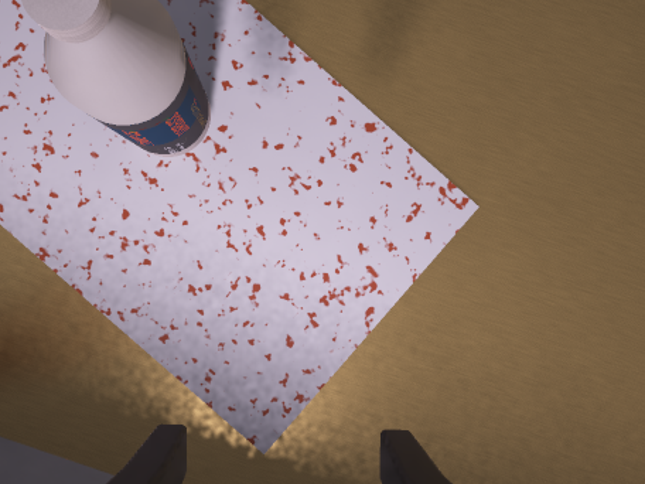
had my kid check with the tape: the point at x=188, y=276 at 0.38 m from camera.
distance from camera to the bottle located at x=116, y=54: 0.205 m
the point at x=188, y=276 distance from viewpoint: 0.38 m
